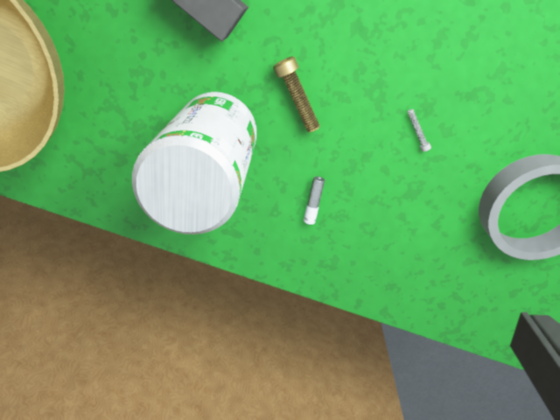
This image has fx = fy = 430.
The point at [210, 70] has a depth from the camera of 34.6 cm.
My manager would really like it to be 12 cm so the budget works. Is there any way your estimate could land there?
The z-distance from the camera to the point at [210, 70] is 34.6 cm.
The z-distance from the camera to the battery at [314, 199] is 38.3 cm.
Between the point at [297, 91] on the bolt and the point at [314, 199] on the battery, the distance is 9.8 cm.
